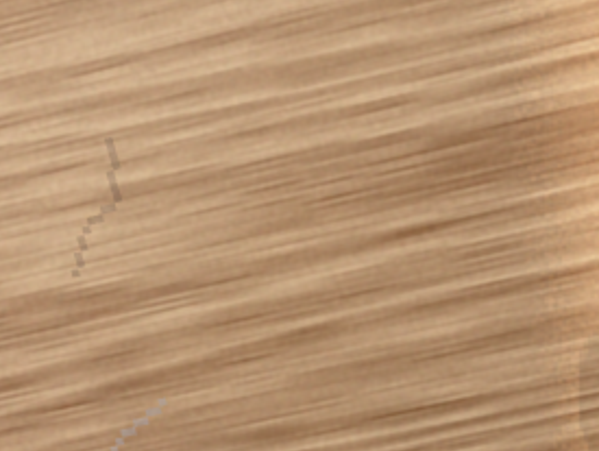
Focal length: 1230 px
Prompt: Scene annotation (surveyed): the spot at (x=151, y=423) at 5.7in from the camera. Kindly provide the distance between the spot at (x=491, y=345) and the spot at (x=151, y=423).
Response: 1.6in.

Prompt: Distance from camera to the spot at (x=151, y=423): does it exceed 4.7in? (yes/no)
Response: Yes.

